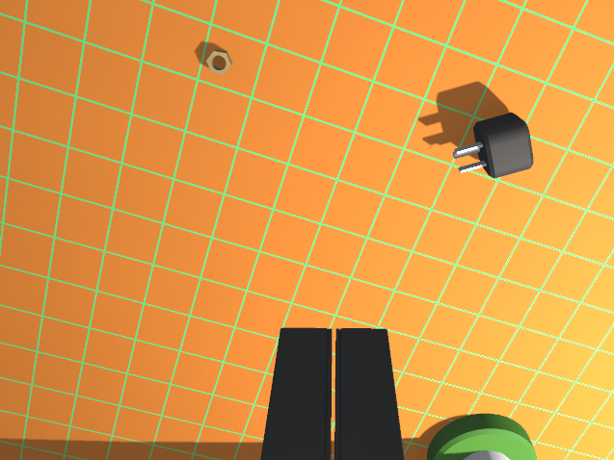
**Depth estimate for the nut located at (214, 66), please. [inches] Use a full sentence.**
The camera is separated from the nut located at (214, 66) by 13.7 in.

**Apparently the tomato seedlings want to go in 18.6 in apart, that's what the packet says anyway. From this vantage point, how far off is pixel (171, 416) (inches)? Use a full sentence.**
Seen from the camera, pixel (171, 416) lies at a depth of 18.6 in.

